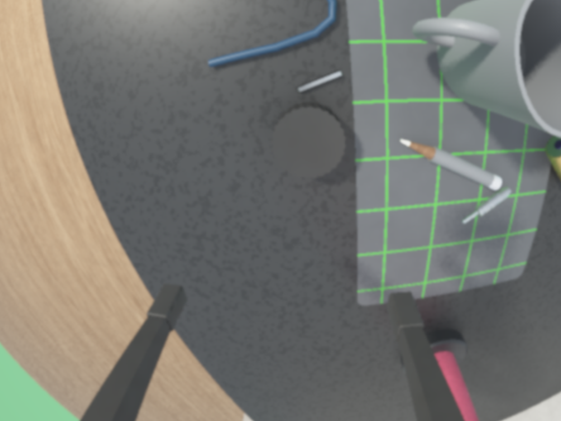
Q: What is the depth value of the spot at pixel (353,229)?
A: The spot at pixel (353,229) has a depth from the camera of 10.3 in.
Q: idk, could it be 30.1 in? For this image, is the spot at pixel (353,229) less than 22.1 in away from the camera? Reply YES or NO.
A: YES
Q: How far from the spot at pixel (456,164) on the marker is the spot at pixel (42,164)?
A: The 3D distance between the spot at pixel (456,164) on the marker and the spot at pixel (42,164) comes to 66.5 in.
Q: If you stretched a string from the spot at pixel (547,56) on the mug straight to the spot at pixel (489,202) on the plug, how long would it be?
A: Measured in 3D, the distance from the spot at pixel (547,56) on the mug to the spot at pixel (489,202) on the plug is 5.5 in.
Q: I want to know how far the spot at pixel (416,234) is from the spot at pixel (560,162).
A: A straight line from the spot at pixel (416,234) to the spot at pixel (560,162) would be 6.2 in long.
